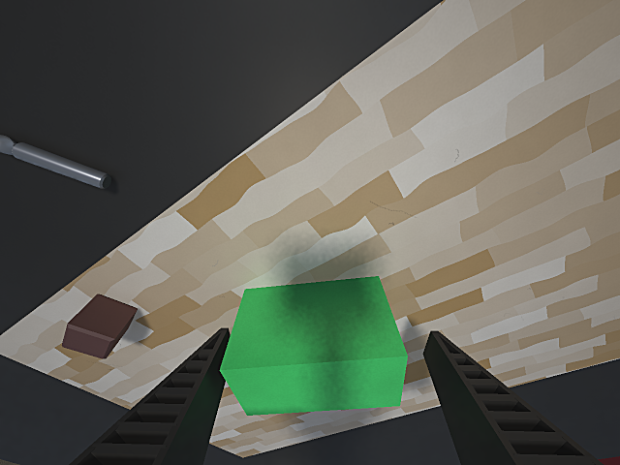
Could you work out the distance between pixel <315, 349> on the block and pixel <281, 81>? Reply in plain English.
About 101 mm apart.
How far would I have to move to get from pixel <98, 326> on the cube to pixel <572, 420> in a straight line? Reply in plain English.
They're about 396 mm apart.
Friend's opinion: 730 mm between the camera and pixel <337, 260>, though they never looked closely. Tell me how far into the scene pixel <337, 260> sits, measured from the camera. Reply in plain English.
It's about 122 mm away.
